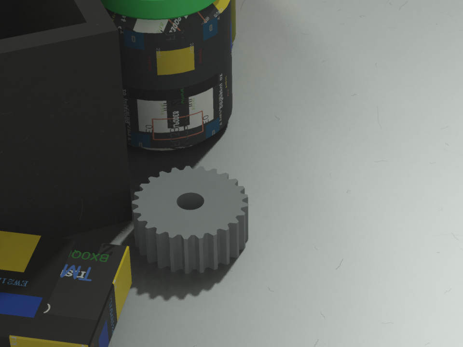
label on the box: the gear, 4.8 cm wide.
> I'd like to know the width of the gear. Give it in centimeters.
4.8 cm
